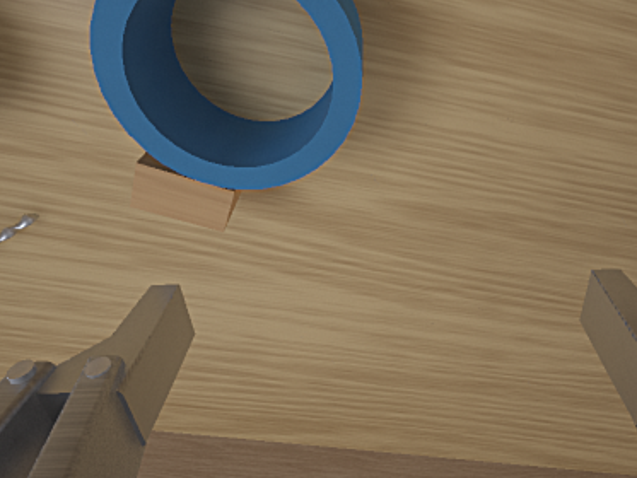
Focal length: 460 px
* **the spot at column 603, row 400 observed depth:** 13.7 in.
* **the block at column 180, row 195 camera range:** 8.6 in.
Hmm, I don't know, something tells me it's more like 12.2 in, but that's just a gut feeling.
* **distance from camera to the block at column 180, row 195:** 8.6 in.
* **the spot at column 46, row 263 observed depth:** 11.9 in.
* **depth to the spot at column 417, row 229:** 10.4 in.
